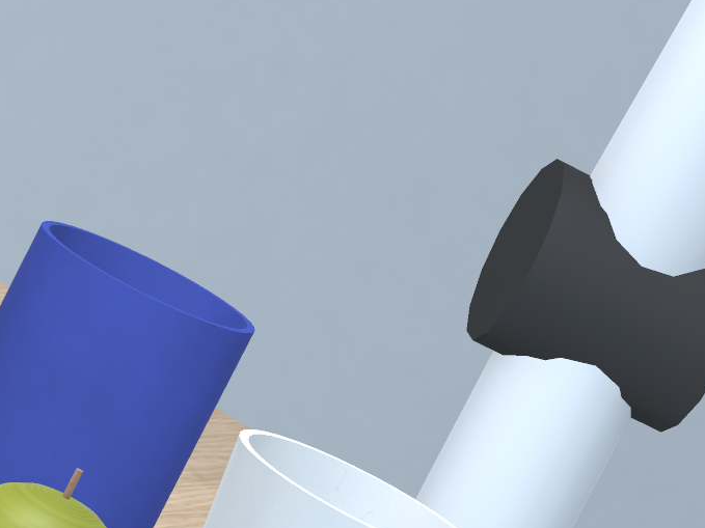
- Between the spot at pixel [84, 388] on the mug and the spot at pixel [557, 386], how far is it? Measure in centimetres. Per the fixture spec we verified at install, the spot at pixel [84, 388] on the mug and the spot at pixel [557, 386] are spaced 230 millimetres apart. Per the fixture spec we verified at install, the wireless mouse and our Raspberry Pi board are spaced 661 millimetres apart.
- 23 centimeters
